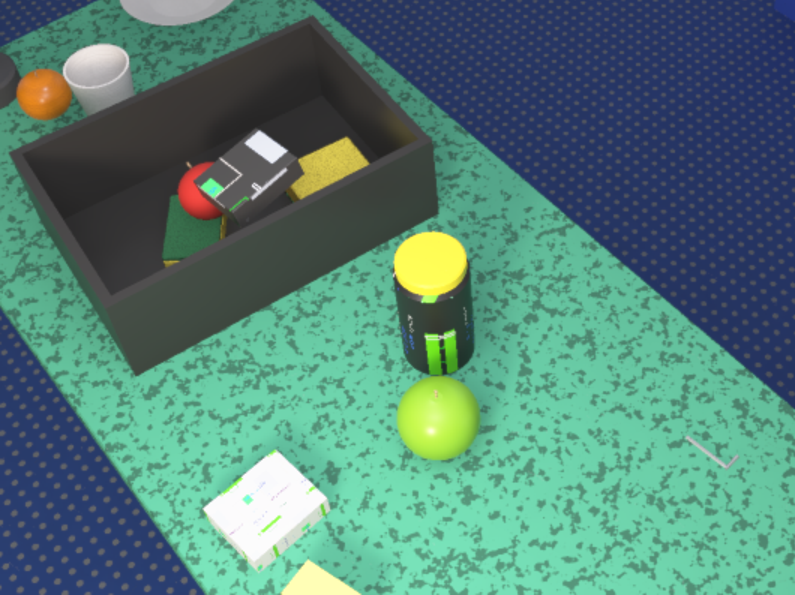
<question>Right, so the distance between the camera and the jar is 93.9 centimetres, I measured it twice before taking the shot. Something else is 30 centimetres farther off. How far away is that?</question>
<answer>123.9 centimetres.</answer>
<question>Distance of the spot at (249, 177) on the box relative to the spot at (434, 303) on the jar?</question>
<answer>~21.5 centimetres.</answer>
